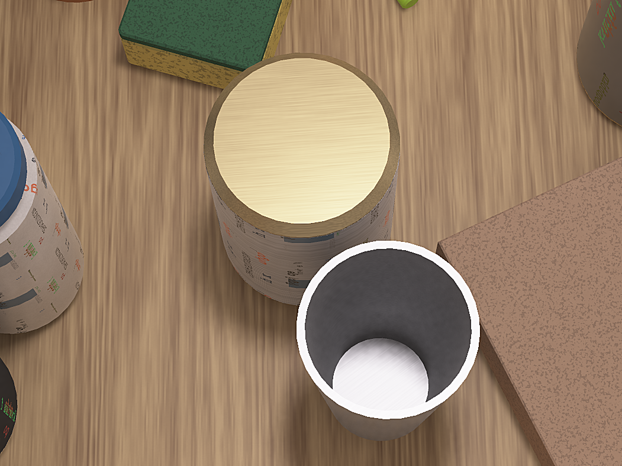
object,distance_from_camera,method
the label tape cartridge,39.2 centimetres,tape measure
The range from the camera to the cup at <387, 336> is 67.8 centimetres.
